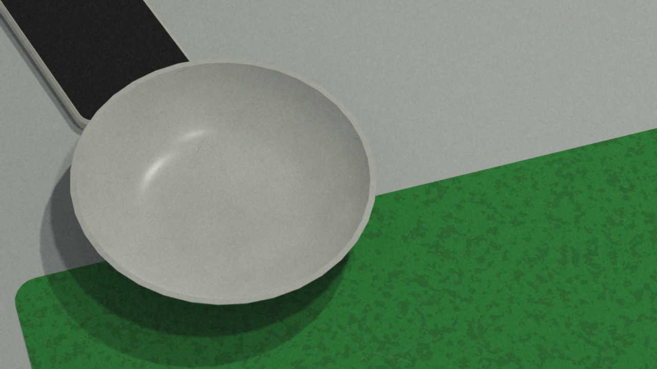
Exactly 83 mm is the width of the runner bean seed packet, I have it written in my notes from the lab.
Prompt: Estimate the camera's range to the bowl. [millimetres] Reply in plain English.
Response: It's about 858 mm away.

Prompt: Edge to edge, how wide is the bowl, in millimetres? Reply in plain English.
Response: Probably around 147 mm.

